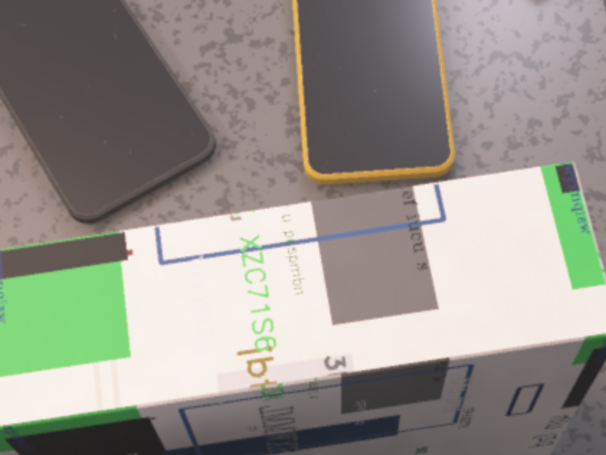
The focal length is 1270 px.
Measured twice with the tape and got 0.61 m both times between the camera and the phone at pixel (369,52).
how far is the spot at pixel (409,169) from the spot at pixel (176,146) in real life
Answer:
0.11 m
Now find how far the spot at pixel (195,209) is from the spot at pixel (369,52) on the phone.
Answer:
0.11 m
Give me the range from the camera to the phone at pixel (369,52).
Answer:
0.61 m
